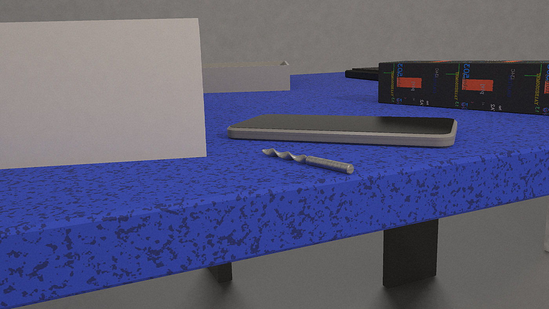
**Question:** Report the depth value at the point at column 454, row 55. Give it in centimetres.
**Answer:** 386.5 cm

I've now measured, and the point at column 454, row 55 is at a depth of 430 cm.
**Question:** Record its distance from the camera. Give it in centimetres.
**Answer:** 430 cm

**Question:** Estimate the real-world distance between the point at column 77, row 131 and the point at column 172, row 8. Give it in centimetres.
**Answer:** 410.4 cm

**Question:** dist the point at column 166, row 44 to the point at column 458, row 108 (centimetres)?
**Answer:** 31.6 cm

